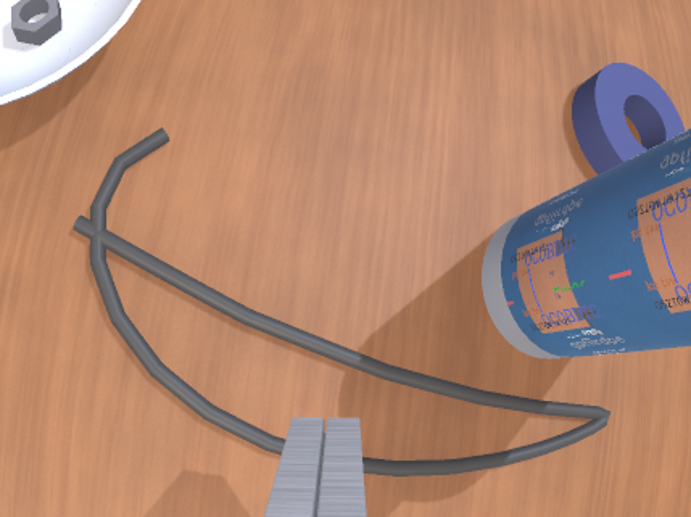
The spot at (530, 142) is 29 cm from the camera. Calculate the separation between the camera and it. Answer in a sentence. That's given as 29 cm.
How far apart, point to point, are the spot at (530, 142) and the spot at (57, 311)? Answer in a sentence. I get 26 cm.
